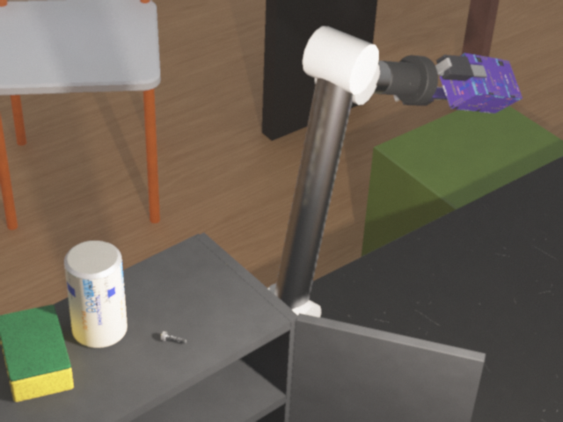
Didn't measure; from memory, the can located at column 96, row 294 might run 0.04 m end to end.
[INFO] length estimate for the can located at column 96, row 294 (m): 0.13
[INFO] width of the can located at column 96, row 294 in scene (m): 0.06
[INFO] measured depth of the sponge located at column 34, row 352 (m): 1.26
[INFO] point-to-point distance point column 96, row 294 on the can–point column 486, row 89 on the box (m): 0.84
